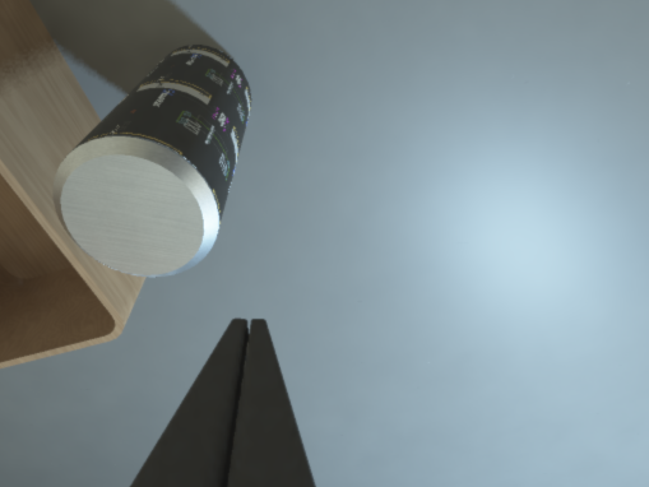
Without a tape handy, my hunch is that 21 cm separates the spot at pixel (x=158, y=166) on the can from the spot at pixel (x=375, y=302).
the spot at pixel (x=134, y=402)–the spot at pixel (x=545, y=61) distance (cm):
40.6
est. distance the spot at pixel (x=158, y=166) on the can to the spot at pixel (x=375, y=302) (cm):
24
